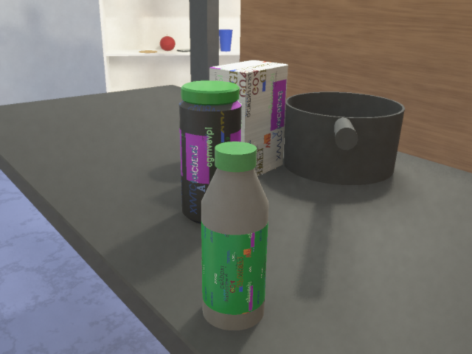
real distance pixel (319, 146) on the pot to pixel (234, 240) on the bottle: 33cm
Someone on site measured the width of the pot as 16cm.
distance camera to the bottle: 35cm
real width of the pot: 16cm
